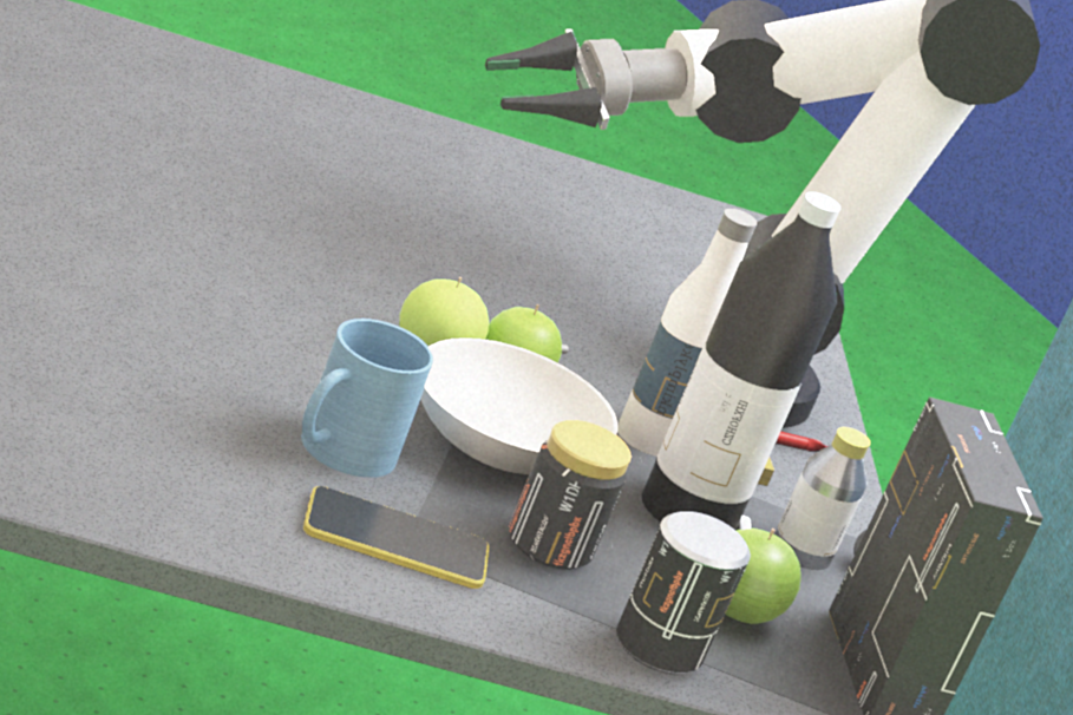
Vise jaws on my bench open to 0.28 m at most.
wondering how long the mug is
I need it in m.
0.13 m
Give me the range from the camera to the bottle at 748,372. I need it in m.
2.33 m
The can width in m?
0.07 m
